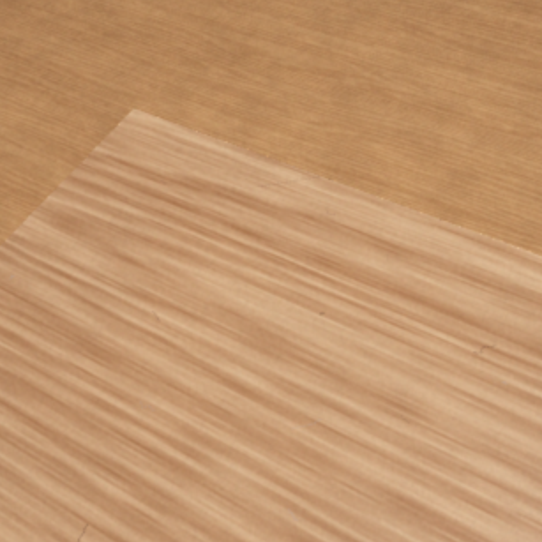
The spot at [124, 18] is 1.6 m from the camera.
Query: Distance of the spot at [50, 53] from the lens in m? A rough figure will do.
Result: 1.55 m
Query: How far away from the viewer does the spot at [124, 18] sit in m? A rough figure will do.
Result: 1.6 m
